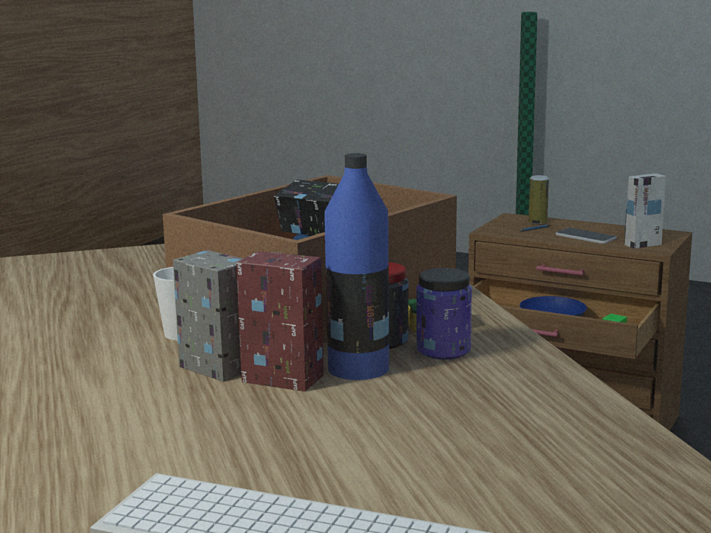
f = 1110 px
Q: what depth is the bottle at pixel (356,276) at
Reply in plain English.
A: It's about 1513 mm away.
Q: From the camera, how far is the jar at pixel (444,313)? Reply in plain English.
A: I'd estimate 1602 mm.
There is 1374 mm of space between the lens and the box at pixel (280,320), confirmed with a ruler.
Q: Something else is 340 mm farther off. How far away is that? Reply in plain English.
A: It works out to 1714 mm.
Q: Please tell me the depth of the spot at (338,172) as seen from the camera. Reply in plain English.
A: Depth: 4674 mm.
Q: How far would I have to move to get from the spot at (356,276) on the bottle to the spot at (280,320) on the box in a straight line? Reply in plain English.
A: 110 mm
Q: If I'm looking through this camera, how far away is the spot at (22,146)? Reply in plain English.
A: That's 4007 mm.
